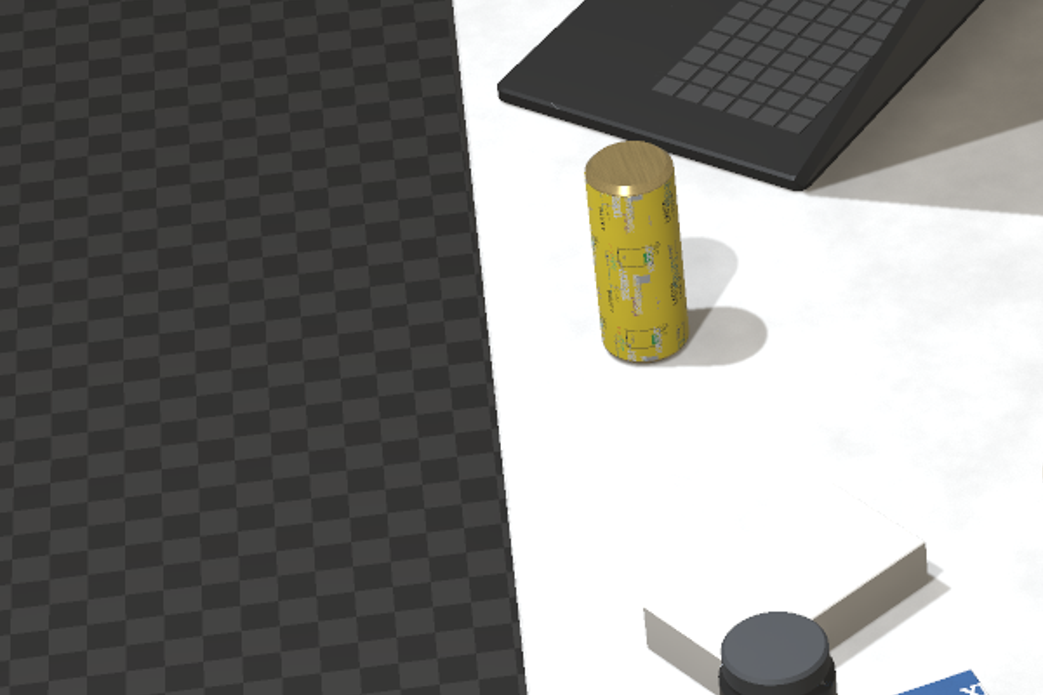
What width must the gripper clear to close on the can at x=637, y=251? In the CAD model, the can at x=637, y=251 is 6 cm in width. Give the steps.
Physical size = 6.0 cm (from the question)
So the width is 6.0 cm.
